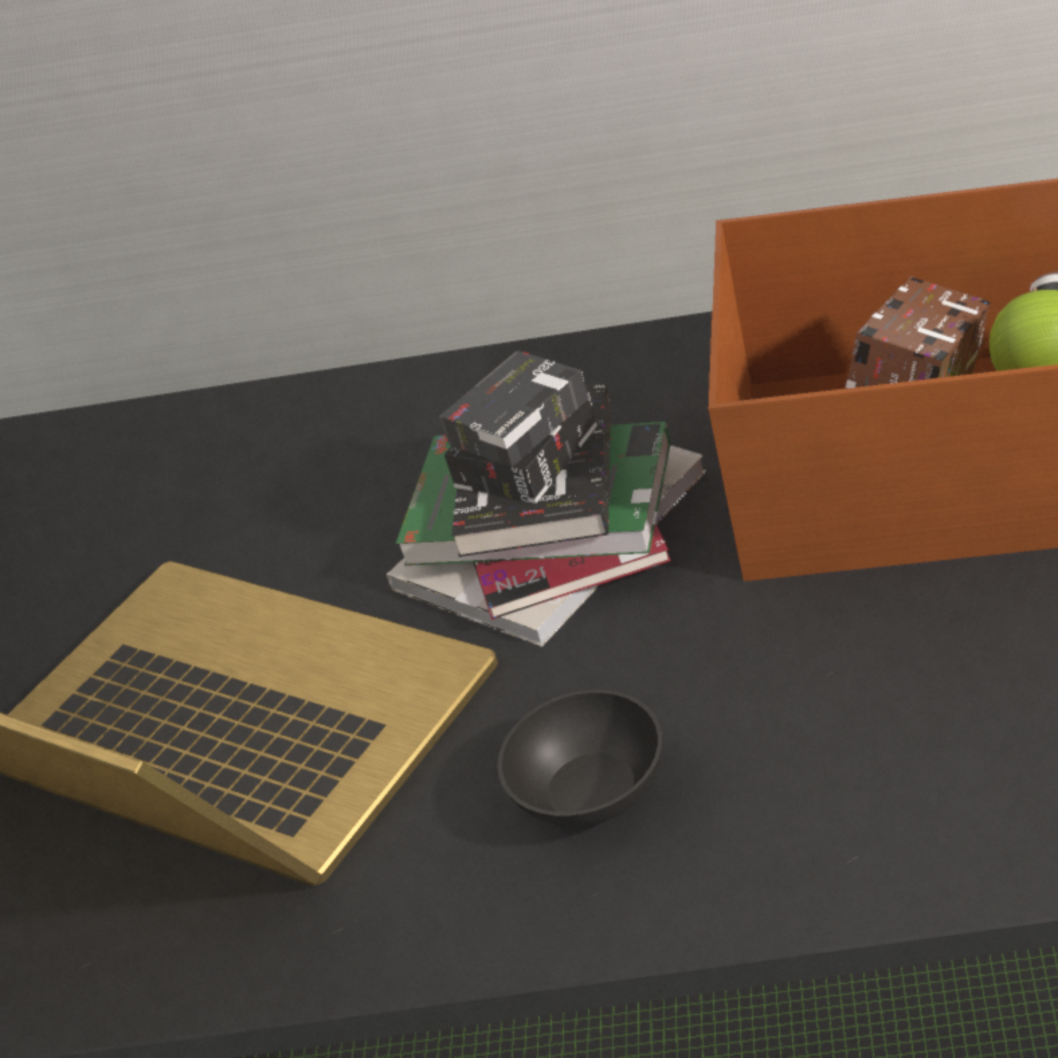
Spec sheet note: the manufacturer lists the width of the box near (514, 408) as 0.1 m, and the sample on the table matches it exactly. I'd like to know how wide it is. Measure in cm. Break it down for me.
Real size: about 10.0 cm, as given
Answer: 10.0 cm
